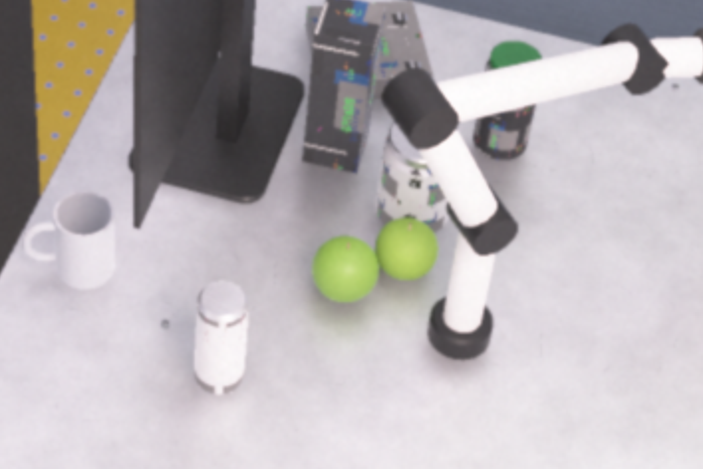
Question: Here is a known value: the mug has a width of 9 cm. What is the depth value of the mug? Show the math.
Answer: Physical span ≈ 9.0 cm (from the question)
Endpoints: (54, 214), (112, 272)
Span in pixels = √((112 - 54)² + (272 - 214)²) = 82 px
Focal length ≈ 1980 px
Distance from the camera = focal length × physical span / span in pixels = 1980 × 9.0 / 82 = 217.3 cm
